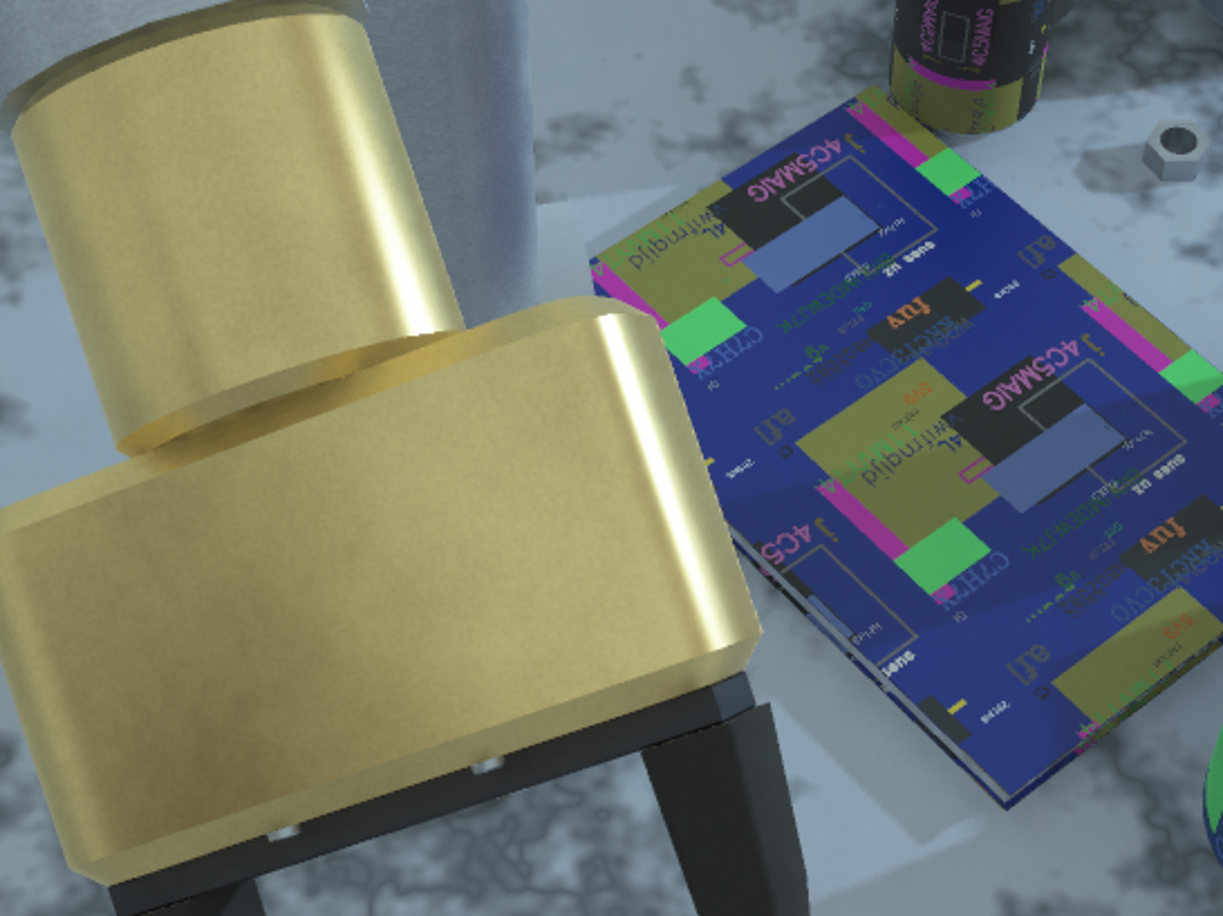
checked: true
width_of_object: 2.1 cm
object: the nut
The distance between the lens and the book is 83.4 cm.
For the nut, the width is 2.1 cm.
